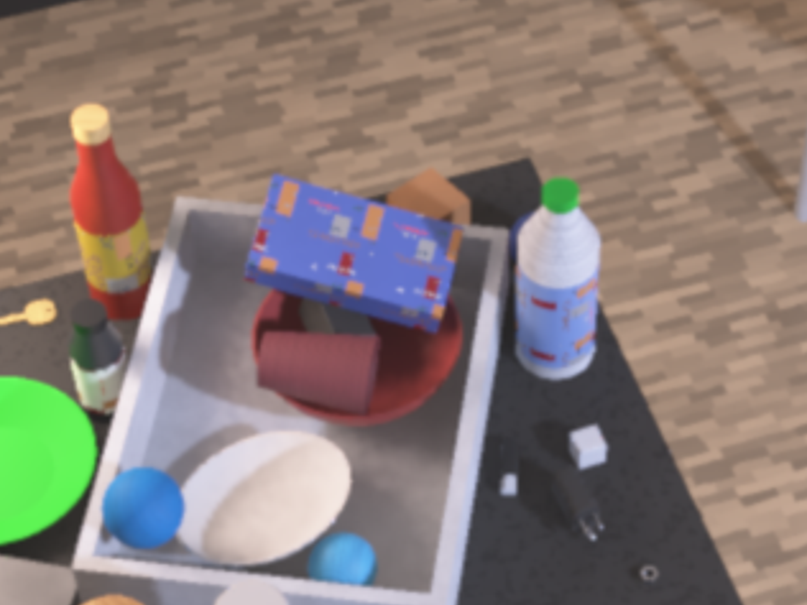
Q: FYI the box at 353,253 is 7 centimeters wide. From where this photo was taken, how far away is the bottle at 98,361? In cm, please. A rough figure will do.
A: 145 centimeters
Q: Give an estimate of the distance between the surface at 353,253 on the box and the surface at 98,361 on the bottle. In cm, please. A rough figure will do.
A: 18 centimeters
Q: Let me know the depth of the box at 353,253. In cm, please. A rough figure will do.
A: 148 centimeters
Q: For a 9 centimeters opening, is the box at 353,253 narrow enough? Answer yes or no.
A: yes
